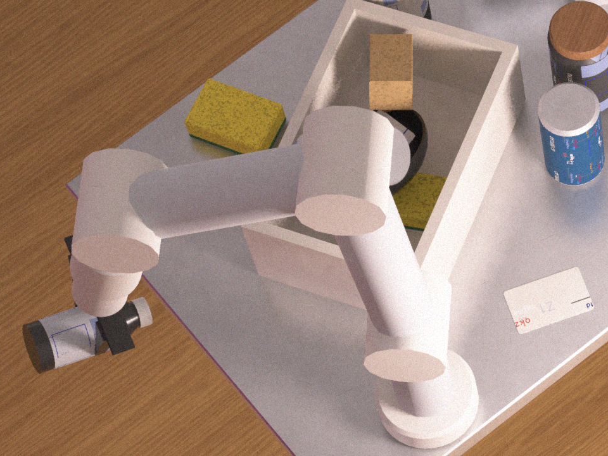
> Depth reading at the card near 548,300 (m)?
2.96 meters
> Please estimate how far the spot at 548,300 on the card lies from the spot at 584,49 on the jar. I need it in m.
0.27 meters
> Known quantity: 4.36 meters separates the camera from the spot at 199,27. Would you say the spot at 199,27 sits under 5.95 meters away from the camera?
yes
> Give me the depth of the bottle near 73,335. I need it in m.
3 meters
